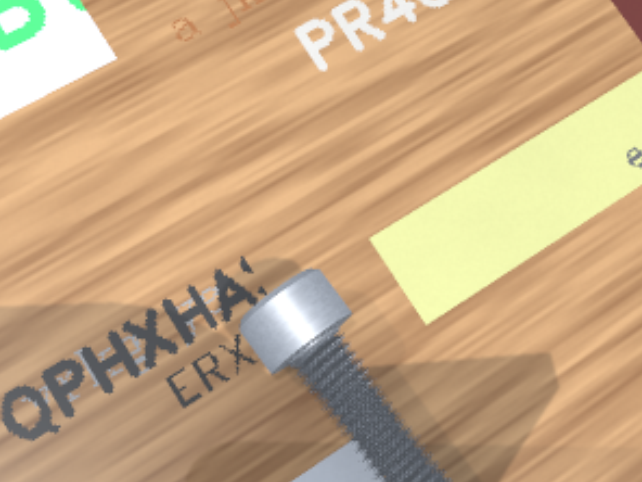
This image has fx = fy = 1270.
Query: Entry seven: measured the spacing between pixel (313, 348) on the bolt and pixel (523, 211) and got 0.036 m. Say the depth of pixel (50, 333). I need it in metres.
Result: 0.154 m
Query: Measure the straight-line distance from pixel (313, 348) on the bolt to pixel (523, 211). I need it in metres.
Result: 0.036 m
